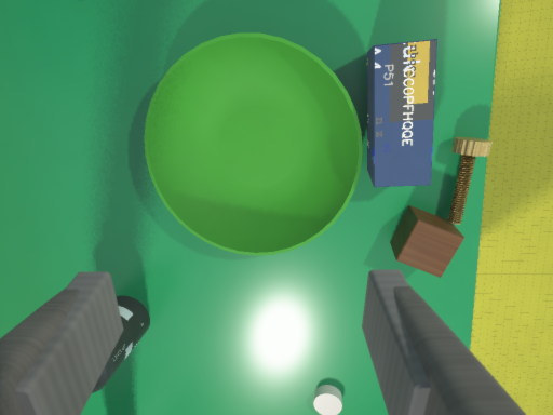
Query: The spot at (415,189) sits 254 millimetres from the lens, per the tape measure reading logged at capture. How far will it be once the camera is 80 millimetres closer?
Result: That comes to 174 millimetres.
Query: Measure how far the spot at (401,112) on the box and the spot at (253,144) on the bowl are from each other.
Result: 104 millimetres
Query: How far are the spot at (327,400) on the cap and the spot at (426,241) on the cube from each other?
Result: Straight line: 168 millimetres.
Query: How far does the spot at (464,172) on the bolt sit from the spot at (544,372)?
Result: Straight line: 1107 millimetres.
